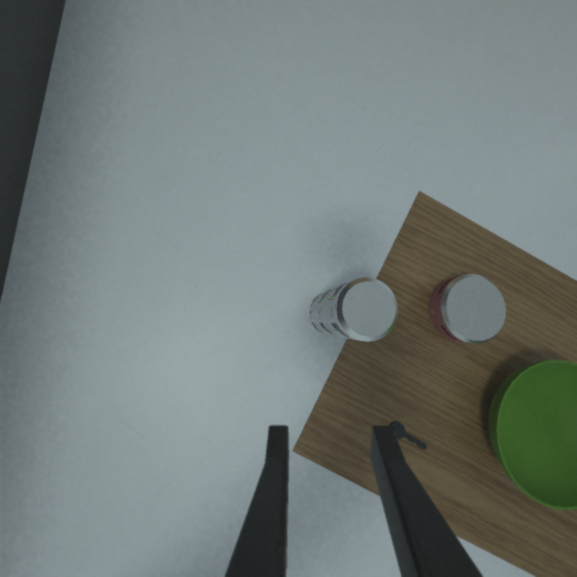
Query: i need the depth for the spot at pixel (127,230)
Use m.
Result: approx. 0.358 meters
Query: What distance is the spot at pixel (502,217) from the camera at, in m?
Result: approx. 0.416 meters
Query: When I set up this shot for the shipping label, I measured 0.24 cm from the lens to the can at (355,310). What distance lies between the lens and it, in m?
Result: Roughly 0.24 meters. The 0.24 cm figure must have the wrong number or unit.
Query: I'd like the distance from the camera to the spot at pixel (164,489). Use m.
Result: approx. 0.332 meters
